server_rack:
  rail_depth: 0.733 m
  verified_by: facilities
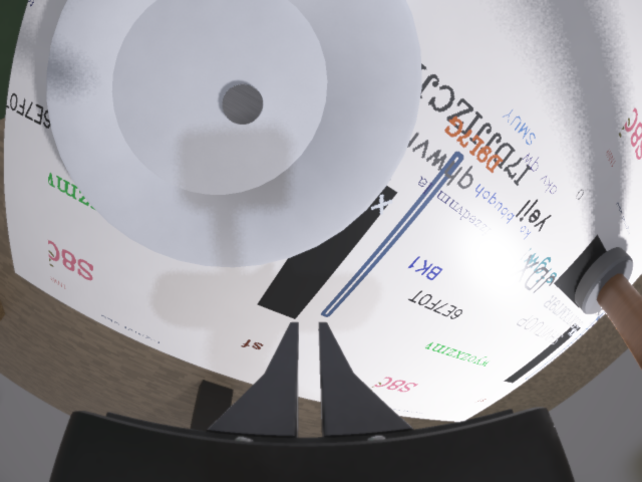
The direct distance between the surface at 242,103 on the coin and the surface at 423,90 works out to 0.102 m.
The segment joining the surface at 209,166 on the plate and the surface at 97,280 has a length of 0.168 m.
